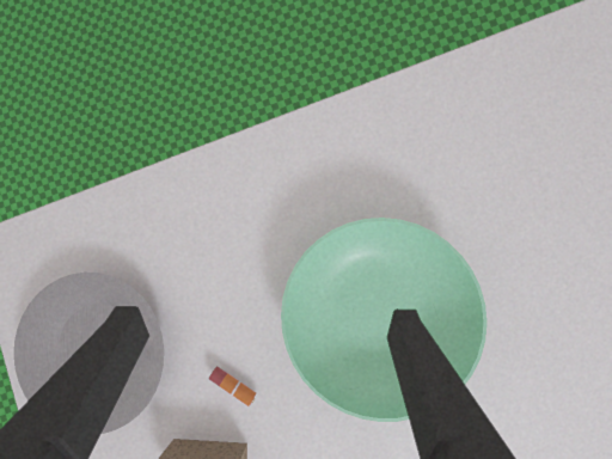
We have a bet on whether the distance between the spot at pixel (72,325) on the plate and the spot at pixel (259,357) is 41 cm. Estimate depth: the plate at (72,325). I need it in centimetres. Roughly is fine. 33
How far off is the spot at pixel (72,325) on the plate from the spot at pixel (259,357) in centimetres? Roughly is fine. 21
